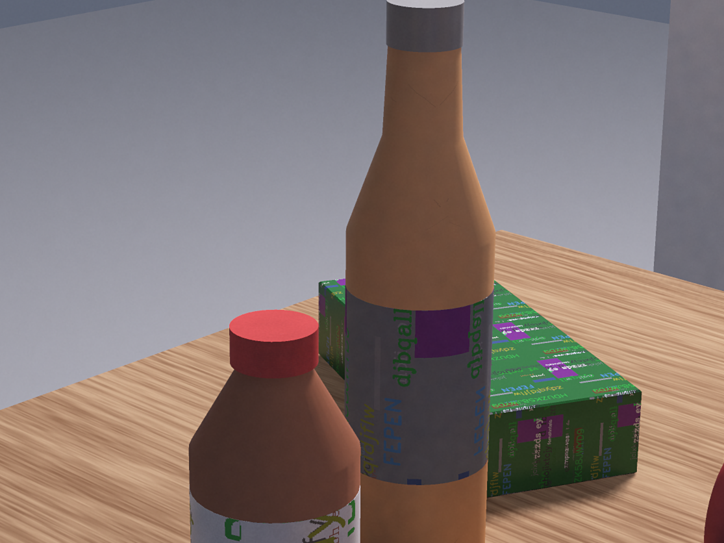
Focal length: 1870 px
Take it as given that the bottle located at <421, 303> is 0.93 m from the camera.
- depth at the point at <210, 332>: 4.39 m
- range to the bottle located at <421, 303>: 0.93 m
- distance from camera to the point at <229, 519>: 0.8 m
